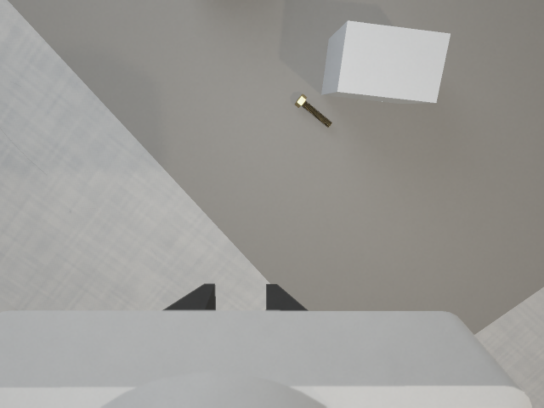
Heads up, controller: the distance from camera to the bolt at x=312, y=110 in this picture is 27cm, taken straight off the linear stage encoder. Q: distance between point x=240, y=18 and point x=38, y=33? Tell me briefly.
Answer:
The distance from point x=240, y=18 to point x=38, y=33 is 13.9cm.
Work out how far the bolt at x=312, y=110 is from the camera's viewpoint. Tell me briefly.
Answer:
The camera sees the bolt at x=312, y=110 at a depth of 27cm.
